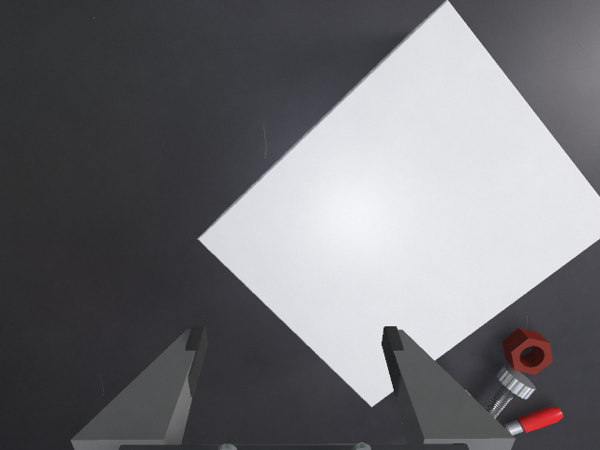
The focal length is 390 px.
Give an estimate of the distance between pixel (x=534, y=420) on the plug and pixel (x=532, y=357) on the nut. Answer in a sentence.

A straight line from pixel (x=534, y=420) on the plug to pixel (x=532, y=357) on the nut would be 6.3 cm long.

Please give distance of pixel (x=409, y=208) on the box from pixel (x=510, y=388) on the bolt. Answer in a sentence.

From pixel (x=409, y=208) on the box to pixel (x=510, y=388) on the bolt it is 20.8 cm.

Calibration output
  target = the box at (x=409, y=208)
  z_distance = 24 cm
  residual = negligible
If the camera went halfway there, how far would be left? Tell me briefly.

Going by the figure you gave, it's 12 cm.

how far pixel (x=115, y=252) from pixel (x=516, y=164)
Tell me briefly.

The Euclidean distance from pixel (x=115, y=252) to pixel (x=516, y=164) measures 31.2 cm.

